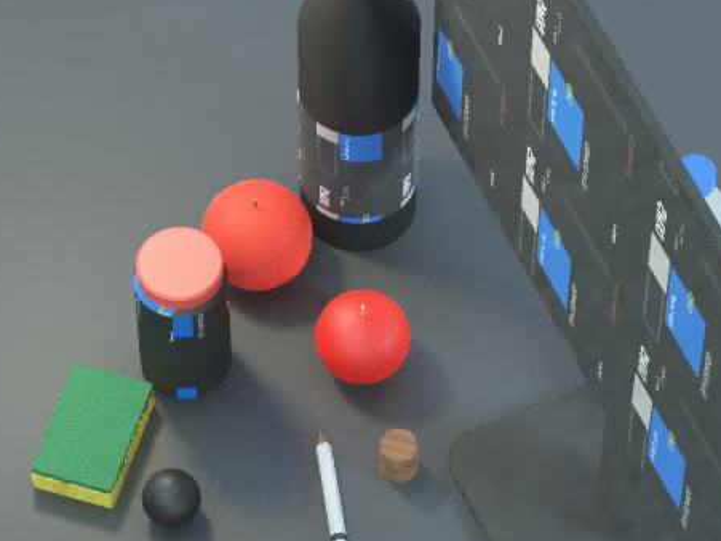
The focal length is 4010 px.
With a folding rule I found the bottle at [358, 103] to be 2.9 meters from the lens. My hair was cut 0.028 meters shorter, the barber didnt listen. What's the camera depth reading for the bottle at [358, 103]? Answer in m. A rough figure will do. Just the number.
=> 2.9
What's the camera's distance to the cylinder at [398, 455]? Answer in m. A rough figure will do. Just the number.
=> 2.9
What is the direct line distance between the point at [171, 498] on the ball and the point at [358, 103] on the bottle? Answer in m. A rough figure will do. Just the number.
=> 0.3
